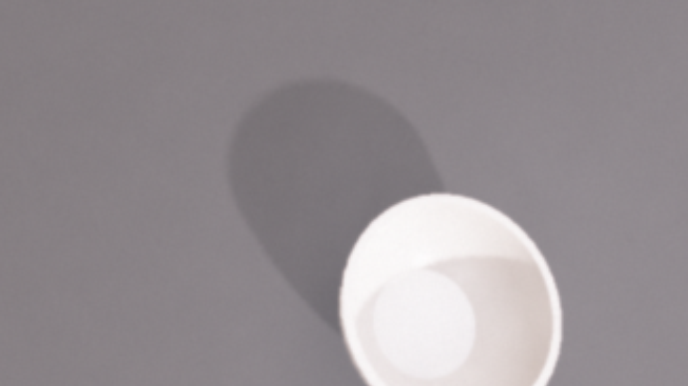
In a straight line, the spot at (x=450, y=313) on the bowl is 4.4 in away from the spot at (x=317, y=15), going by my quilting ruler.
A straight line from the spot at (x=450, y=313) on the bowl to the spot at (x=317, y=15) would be 4.4 in long.
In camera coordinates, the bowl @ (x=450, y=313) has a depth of 7.3 in.
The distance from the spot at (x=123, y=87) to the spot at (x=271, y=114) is 1.7 in.
